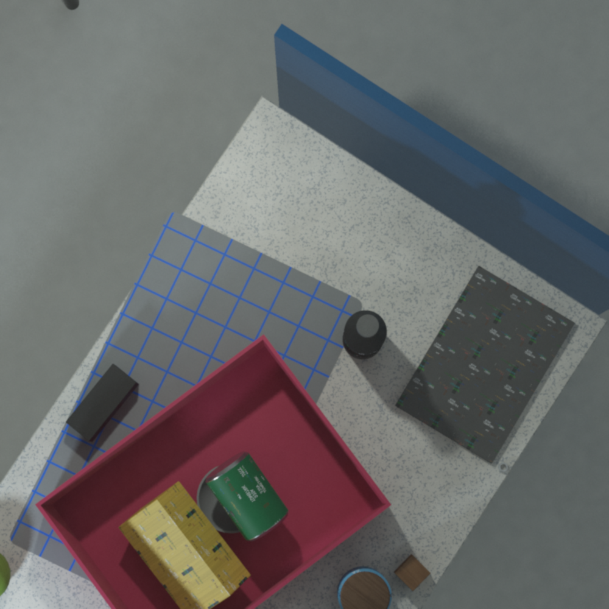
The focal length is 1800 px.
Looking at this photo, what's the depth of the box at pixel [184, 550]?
2.54 metres

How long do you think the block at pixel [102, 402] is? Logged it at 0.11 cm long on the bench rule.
It looks closer to 0.11 metres, so I'd double-check that 0.11 cm.

